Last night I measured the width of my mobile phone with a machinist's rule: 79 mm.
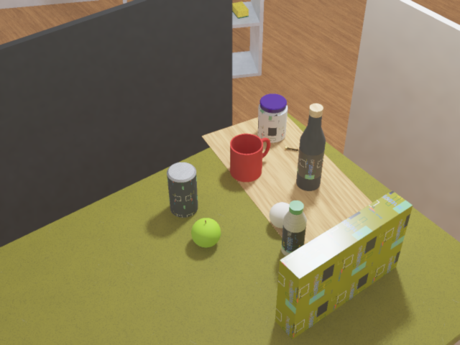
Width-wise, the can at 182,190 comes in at 63 mm.
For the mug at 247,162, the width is 76 mm.
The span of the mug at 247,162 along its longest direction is 118 mm.
